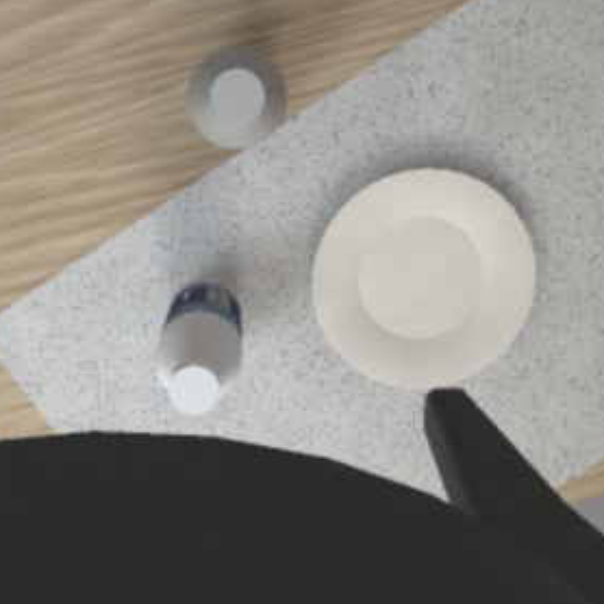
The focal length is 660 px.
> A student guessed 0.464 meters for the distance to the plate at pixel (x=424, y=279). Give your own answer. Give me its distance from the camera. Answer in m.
Close to 0.552 meters.
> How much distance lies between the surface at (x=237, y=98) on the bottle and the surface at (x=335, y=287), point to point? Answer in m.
I'd say 0.222 meters.
